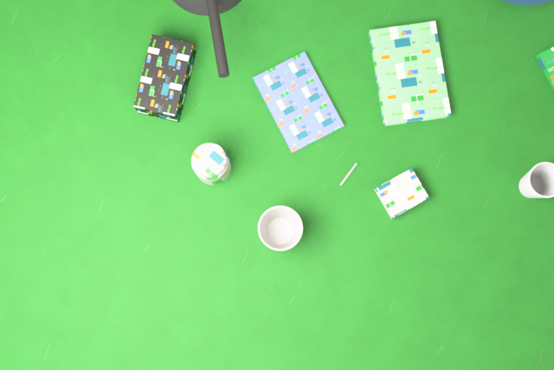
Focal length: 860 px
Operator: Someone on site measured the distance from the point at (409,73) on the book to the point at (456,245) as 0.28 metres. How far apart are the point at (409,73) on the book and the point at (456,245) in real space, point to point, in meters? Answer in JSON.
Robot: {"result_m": 0.28}
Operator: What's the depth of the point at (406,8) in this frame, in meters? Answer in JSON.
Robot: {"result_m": 1.39}
